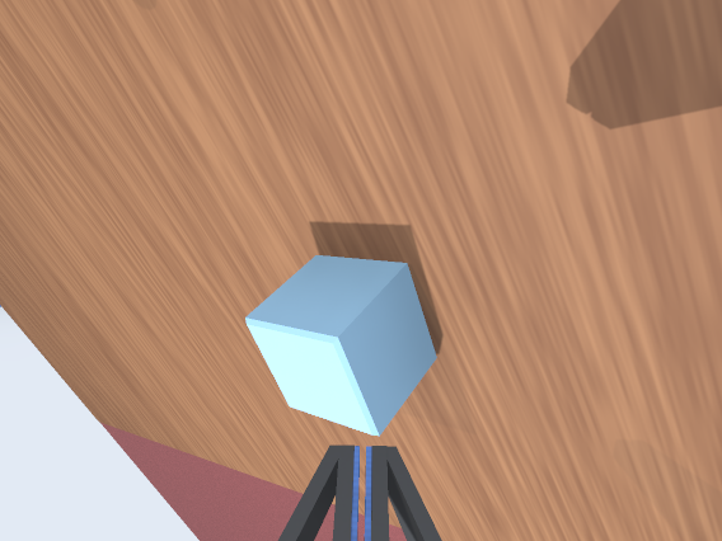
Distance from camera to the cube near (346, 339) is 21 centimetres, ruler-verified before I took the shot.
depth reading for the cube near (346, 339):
21 centimetres.
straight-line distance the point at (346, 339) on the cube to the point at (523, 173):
9 centimetres.
